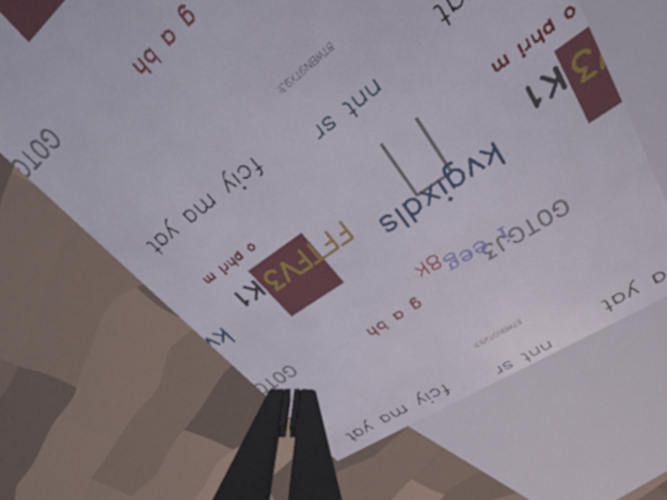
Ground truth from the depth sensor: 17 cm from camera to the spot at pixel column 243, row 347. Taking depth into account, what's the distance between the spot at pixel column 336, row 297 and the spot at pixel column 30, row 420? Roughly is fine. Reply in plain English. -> Straight line: 16 cm.
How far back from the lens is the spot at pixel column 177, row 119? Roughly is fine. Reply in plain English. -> 13 cm.
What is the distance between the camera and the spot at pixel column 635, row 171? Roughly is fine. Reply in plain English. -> The depth is 13 cm.
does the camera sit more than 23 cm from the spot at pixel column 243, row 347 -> No.
